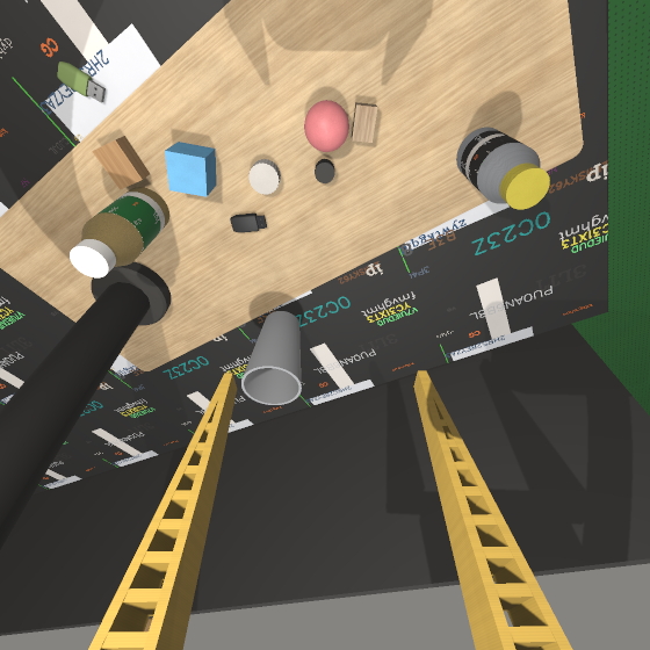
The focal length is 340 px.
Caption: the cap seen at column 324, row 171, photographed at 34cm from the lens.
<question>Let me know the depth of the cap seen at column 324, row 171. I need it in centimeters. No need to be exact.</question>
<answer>34cm.</answer>
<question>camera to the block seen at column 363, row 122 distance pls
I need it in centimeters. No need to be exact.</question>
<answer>31cm.</answer>
